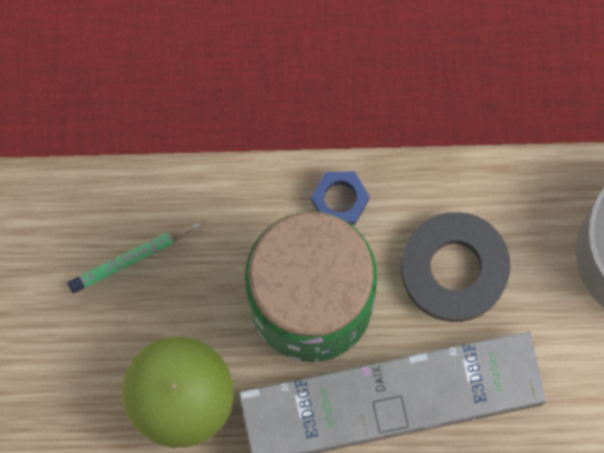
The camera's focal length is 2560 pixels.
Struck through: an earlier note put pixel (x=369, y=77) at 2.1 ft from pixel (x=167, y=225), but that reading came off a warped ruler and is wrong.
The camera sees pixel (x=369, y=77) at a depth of 7.9 ft.
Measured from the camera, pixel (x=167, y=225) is 5.4 ft away.
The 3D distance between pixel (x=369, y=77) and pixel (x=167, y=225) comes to 2.6 ft.
